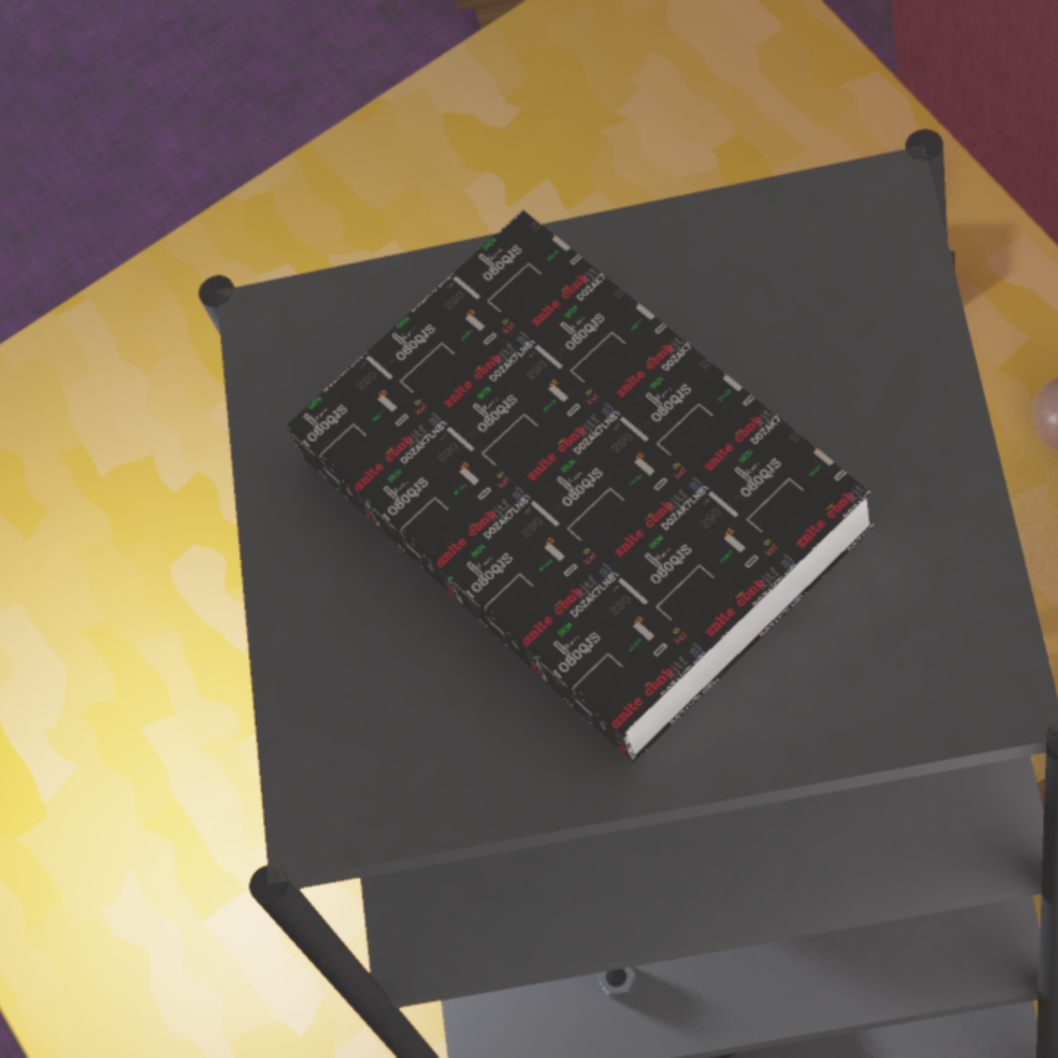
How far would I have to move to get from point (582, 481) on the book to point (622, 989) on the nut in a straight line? 0.447m.
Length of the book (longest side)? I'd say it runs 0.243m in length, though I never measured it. 0.224m.
